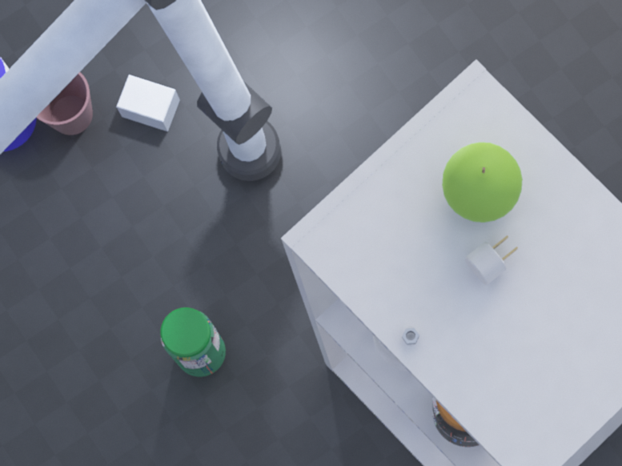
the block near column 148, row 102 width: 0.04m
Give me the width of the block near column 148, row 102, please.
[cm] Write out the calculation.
Actual span ≈ 4.0 cm (as stated)
No estimate is needed, so the answer is 4.0 cm.
